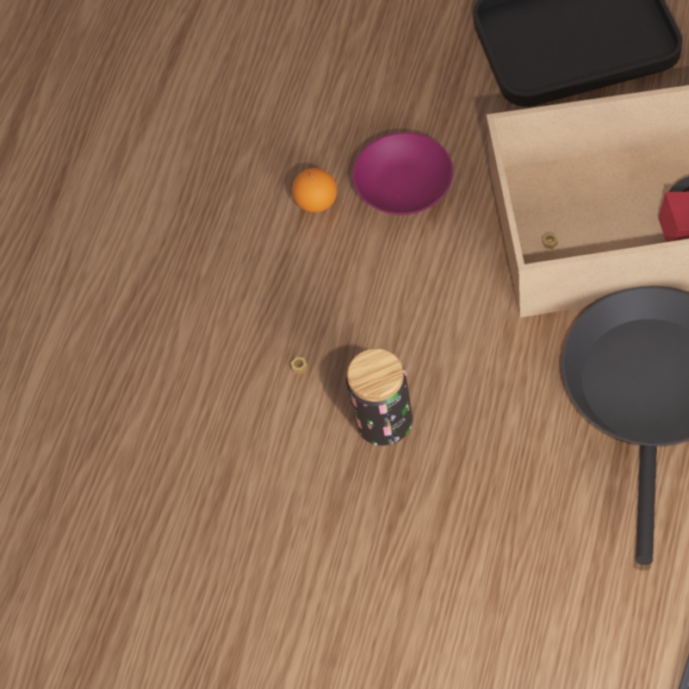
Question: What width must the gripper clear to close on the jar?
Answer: 0.07 m

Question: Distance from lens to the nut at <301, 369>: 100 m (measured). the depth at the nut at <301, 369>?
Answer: About 2.11 m, going by the photo. Is 100 m a typo?

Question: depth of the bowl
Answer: 2.27 m

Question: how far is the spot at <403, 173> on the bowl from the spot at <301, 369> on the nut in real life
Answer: 0.35 m

